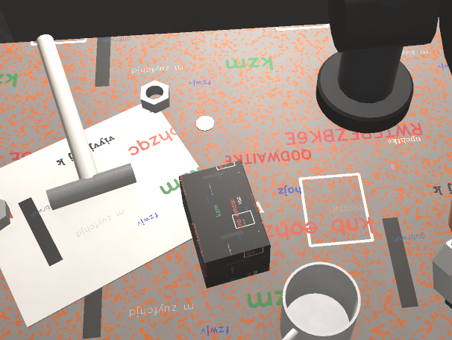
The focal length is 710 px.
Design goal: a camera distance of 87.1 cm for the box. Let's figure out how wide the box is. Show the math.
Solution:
Distance: about 83.3 cm
Opposite edges: (191, 232), (259, 213)
Size in pixels = sqrt((259 - 191)^2 + (232 - 213)^2) = 71 px
True size = distance * size in pixels / focal length = 83.3 * 71 / 710 = 8.3 cm
